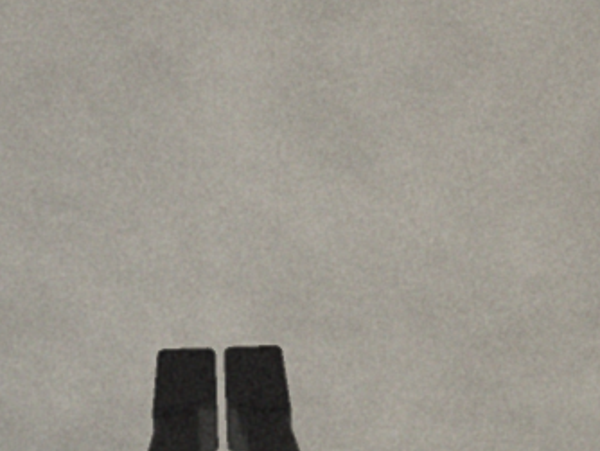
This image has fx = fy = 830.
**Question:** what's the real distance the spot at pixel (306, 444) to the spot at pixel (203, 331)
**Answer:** The segment joining the spot at pixel (306, 444) and the spot at pixel (203, 331) has a length of 4 inches.

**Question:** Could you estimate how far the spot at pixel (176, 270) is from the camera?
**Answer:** The range from the camera to the spot at pixel (176, 270) is 17.3 inches.

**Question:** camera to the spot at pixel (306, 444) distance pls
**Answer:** The spot at pixel (306, 444) has a depth from the camera of 19.9 inches.

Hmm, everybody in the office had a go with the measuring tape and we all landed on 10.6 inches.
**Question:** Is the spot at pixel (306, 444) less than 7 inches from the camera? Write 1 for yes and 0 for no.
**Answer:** 0

